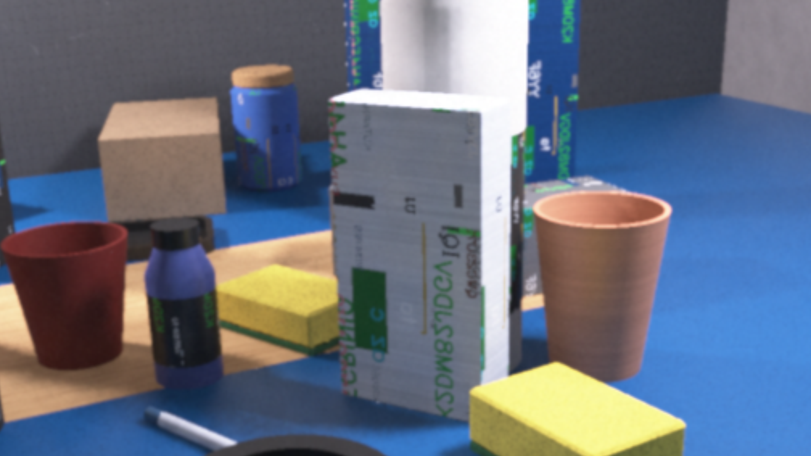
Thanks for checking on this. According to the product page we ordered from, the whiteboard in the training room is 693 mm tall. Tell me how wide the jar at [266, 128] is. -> 66 mm.
